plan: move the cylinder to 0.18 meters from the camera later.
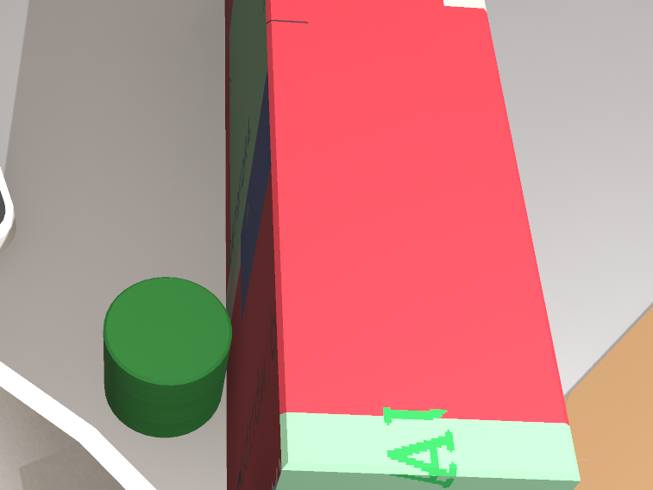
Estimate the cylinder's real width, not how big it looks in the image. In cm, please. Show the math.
Distance from the camera ~ 22.0 cm
Opposite edges: (103, 357), (228, 357)
Size in pixels = 228 - 103 = 125 px
Focal length ~ 1060 px
Real size = distance from the camera * size in pixels / focal length = 22.0 * 125 / 1060 = 2.6 cm
